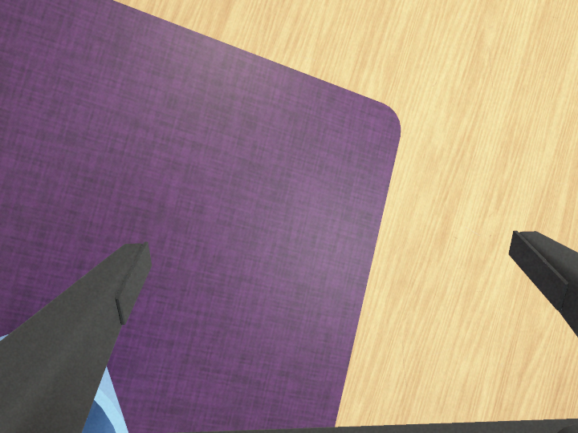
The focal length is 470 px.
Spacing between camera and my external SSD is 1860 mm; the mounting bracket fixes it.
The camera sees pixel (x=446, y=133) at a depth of 287 mm.
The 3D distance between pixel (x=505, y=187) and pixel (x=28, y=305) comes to 275 mm.
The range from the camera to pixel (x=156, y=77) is 234 mm.
